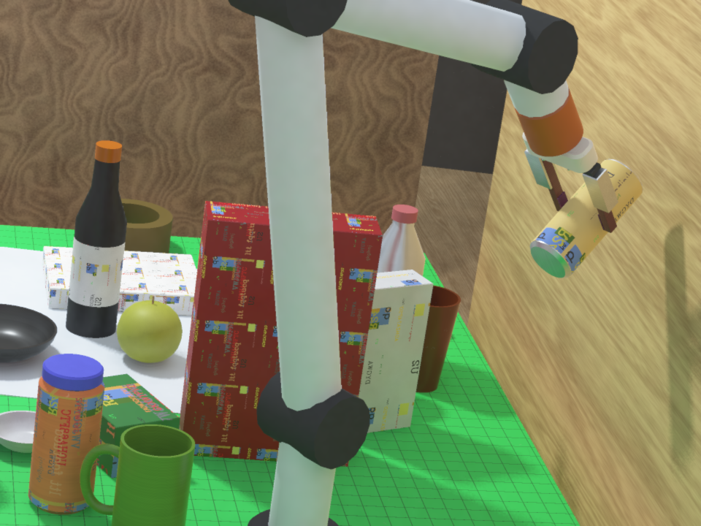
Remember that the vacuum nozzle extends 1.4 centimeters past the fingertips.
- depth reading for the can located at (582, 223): 215 centimeters
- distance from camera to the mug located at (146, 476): 196 centimeters
